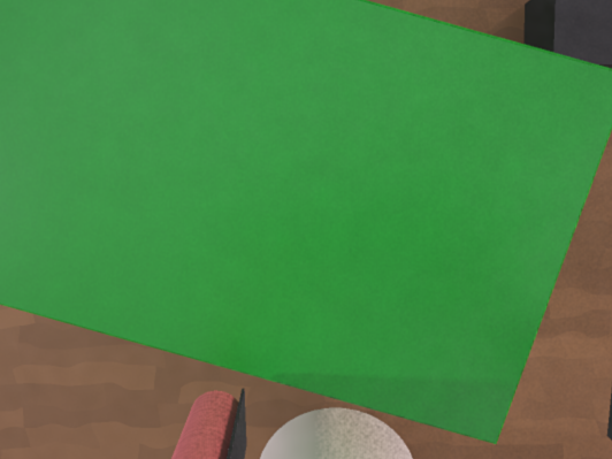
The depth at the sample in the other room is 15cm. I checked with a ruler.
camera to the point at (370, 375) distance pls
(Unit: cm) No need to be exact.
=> 12cm
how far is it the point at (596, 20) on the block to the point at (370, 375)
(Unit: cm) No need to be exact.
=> 14cm
